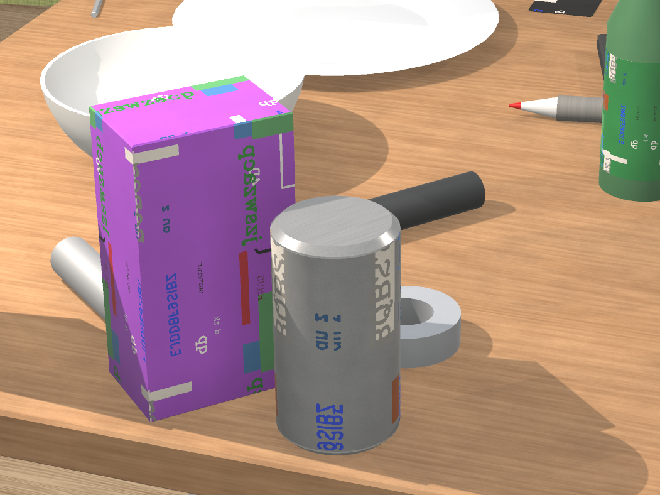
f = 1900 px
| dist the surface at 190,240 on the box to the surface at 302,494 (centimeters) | 14.4 |
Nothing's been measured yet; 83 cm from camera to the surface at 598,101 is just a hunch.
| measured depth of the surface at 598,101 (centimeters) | 136.6 |
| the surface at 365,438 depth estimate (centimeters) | 98.4 |
